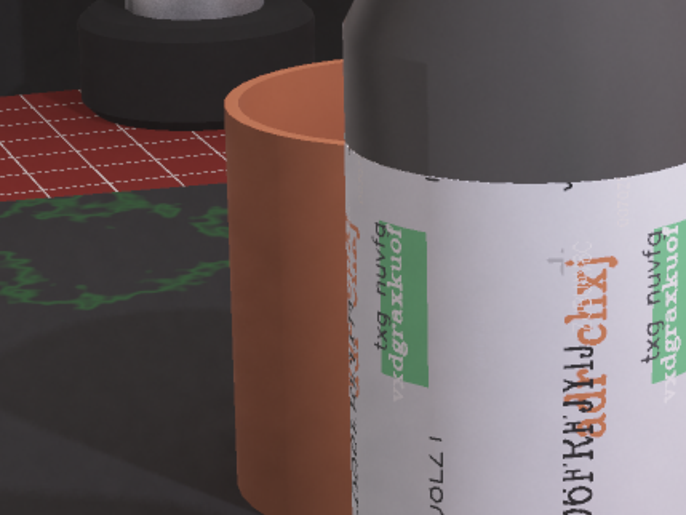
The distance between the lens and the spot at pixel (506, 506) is 474 mm.
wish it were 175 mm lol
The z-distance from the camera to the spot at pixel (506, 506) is 474 mm.
